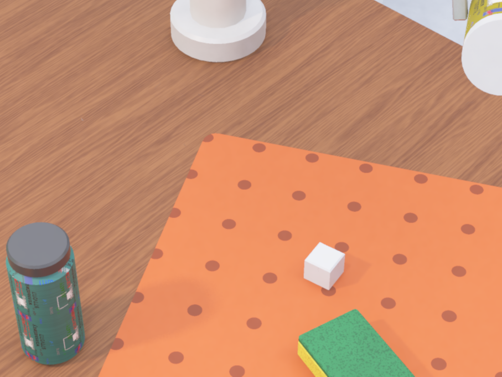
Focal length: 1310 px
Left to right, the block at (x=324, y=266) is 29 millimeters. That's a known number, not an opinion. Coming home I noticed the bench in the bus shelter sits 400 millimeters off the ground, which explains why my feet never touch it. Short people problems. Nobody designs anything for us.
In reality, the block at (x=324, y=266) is 29 millimeters wide.
